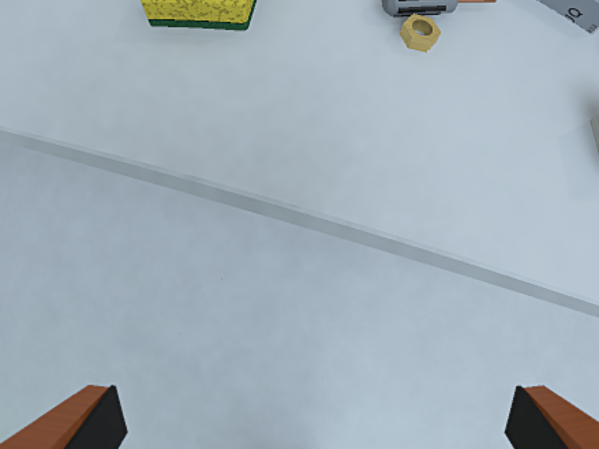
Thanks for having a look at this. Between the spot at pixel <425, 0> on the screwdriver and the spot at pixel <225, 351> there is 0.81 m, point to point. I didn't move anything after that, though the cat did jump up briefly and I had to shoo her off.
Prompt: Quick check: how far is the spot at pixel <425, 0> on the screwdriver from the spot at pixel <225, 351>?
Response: 0.81 m

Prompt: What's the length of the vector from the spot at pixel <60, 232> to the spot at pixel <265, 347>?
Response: 0.58 m

